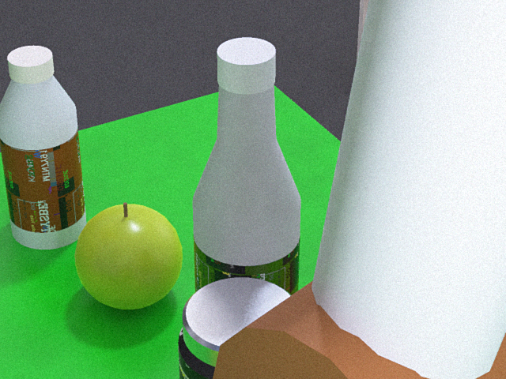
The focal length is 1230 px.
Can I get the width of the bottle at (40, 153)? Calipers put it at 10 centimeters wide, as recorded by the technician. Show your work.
Actual span ≈ 10.0 cm (given)
No estimate is needed, so the answer is 10.0 cm.
